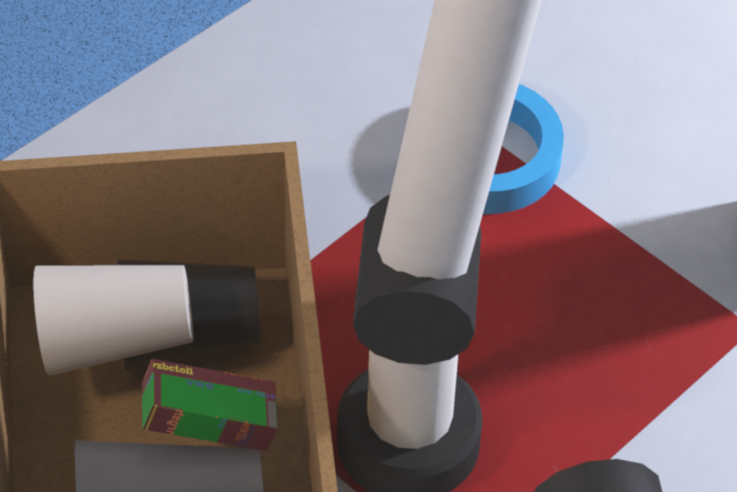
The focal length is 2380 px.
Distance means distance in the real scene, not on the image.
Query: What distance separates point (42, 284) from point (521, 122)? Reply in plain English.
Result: I'd say 406 millimetres.
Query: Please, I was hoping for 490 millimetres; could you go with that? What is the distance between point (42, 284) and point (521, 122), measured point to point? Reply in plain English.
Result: Close to 406 millimetres.
